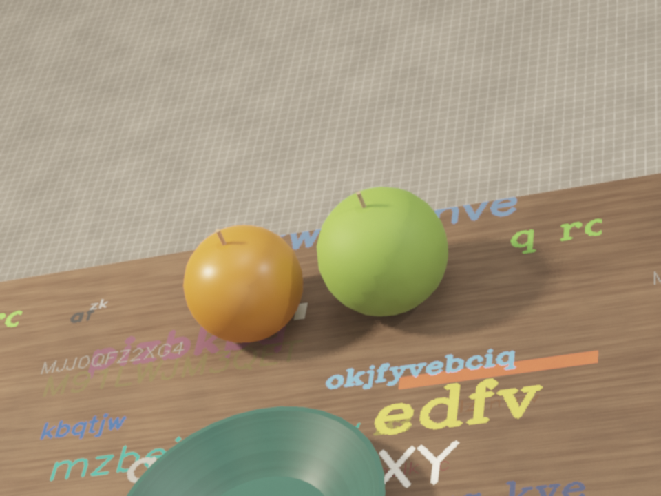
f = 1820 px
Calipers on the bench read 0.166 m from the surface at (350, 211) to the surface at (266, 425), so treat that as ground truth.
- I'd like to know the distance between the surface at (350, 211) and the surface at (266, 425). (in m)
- It comes to 0.166 m.
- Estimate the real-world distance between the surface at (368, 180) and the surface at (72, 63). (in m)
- It comes to 0.854 m.
